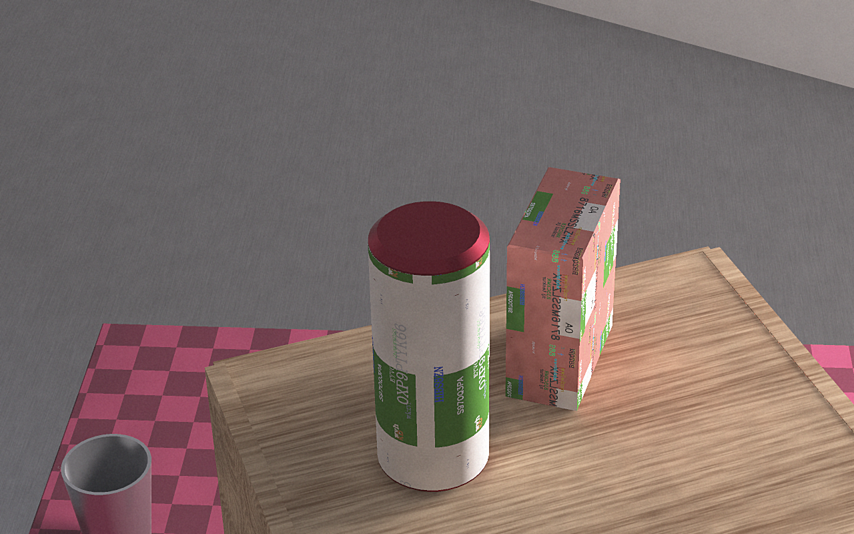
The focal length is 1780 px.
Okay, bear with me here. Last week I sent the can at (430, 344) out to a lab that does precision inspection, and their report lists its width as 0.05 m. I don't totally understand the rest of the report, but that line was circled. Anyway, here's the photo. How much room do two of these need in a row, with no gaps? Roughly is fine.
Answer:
That would be 0.1 m.
